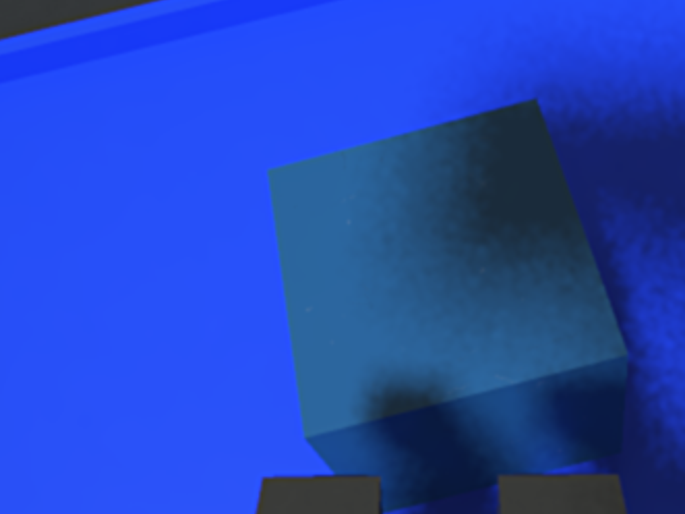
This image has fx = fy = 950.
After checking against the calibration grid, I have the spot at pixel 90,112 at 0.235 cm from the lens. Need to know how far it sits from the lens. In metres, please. I think there's been a mix-up: it looks like 0.235m, not 0.235 cm.
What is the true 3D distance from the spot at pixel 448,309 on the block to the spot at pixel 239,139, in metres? 0.098m
